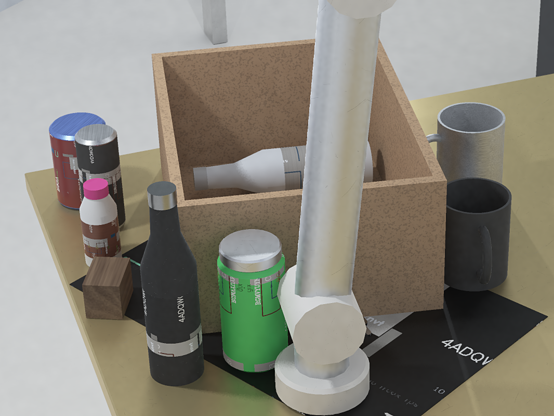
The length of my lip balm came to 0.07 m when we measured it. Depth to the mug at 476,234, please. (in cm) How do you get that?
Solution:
Real span ≈ 13.4 cm
Edge pixels: (476, 290), (479, 177)
Span in pixels = √((479 - 476)² + (290 - 177)²) = 113 px
Focal length ≈ 1470 px
Depth = focal length · real span / span in pixels = 1470 · 13.4 / 113 = 174.3 cm
